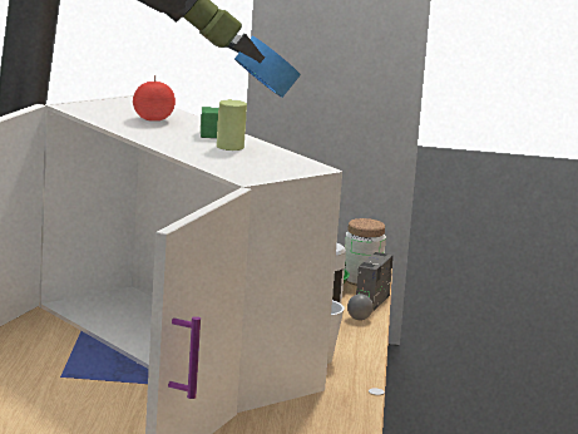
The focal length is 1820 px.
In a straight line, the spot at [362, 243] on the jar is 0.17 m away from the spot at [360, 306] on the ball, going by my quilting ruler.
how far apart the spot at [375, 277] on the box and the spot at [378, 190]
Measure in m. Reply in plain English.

Straight-line distance, the spot at [375, 277] on the box to the spot at [378, 190]: 2.11 m.

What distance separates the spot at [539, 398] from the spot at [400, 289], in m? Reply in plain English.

The segment joining the spot at [539, 398] and the spot at [400, 289] has a length of 0.5 m.

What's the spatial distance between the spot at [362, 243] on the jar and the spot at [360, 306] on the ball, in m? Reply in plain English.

The Euclidean distance from the spot at [362, 243] on the jar to the spot at [360, 306] on the ball measures 0.17 m.

